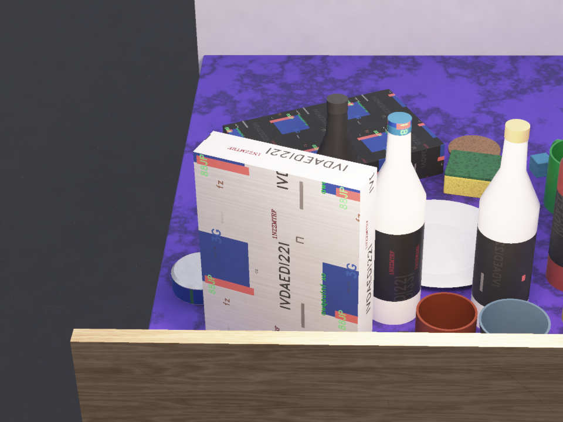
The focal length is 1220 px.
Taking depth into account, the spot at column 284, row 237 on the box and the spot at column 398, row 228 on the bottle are 0.18m apart.
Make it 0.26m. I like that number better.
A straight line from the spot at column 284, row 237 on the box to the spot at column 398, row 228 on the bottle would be 0.18m long.
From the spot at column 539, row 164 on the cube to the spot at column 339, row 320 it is 0.59m.
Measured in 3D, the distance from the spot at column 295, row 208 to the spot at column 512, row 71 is 0.94m.
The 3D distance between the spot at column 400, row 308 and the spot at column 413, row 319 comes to 0.04m.
